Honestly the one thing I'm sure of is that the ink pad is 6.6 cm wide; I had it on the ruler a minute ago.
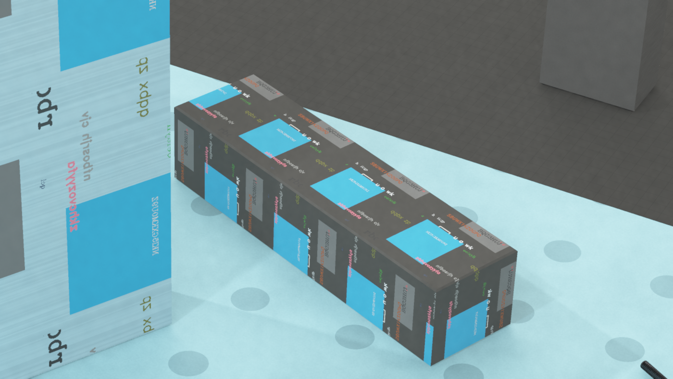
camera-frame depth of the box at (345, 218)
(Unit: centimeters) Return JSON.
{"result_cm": 97.8}
